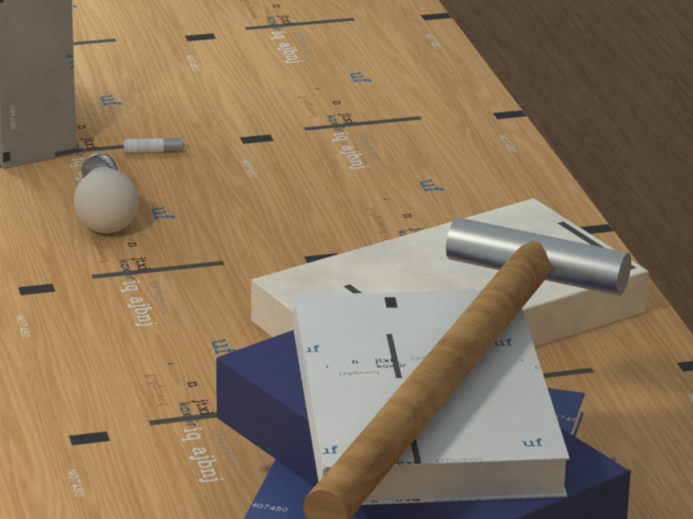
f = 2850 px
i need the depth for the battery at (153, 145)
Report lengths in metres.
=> roughly 2.13 meters
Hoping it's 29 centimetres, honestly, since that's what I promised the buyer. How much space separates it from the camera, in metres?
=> roughly 2.13 meters
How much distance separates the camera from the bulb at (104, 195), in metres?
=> roughly 1.99 meters
